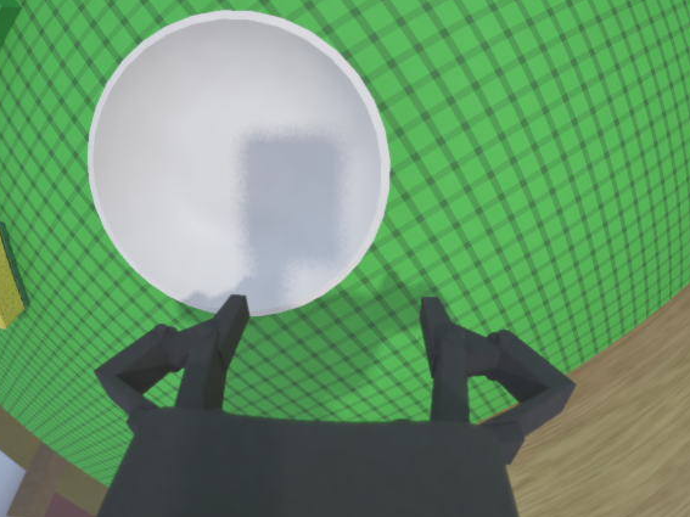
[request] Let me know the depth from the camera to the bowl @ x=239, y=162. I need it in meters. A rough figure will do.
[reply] 0.14m
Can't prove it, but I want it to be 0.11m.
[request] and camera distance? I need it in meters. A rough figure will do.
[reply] 0.14m
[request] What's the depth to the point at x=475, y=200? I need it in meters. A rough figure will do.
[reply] 0.16m
